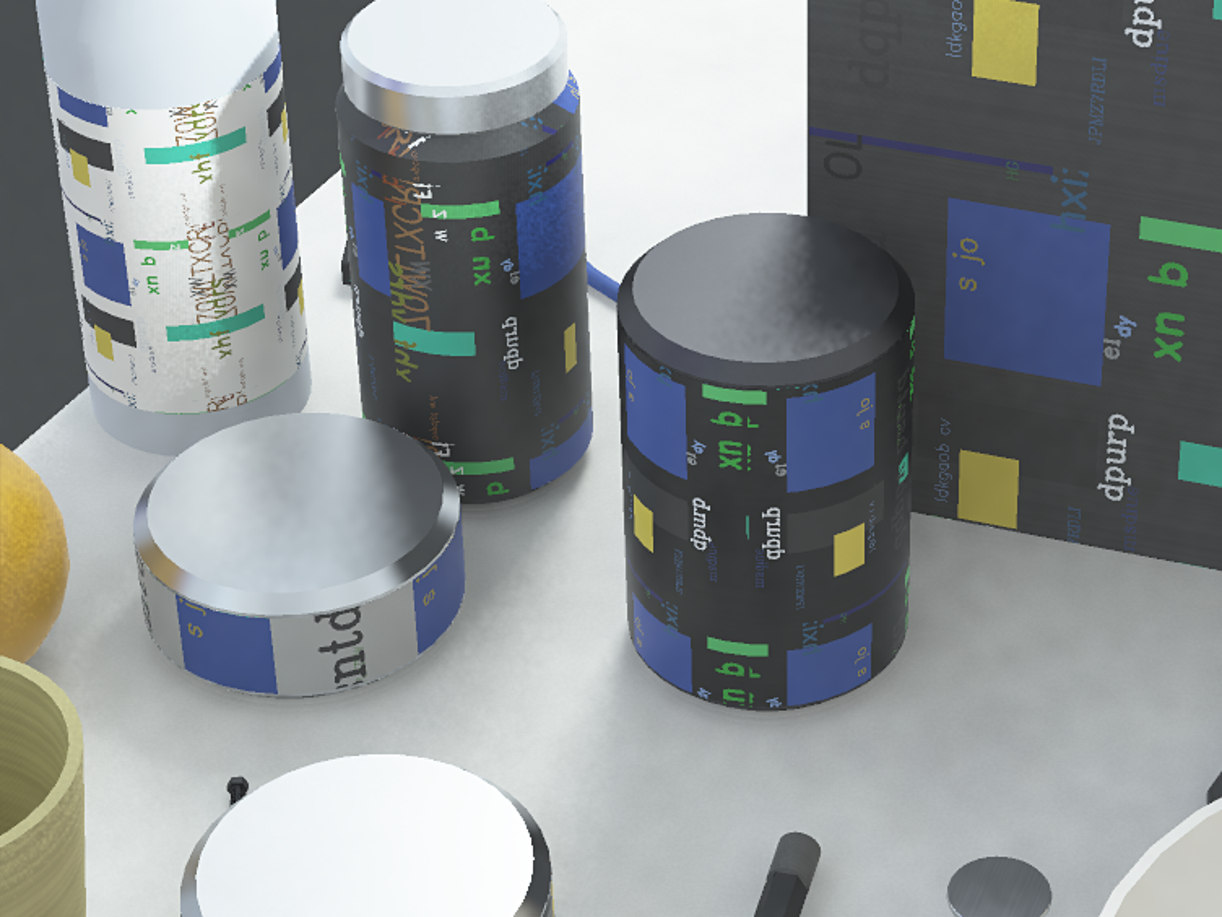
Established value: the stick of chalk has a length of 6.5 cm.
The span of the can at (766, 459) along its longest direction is 12.6 cm.
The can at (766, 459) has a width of 7.2 cm.
